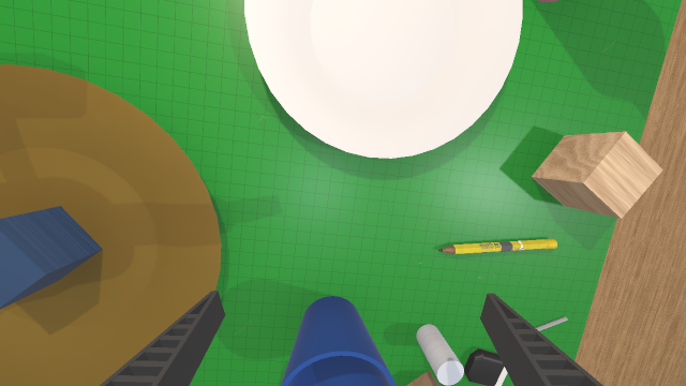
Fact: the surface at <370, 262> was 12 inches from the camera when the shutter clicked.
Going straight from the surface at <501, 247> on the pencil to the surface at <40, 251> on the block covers 17.9 inches.
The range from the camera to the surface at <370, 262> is 12 inches.
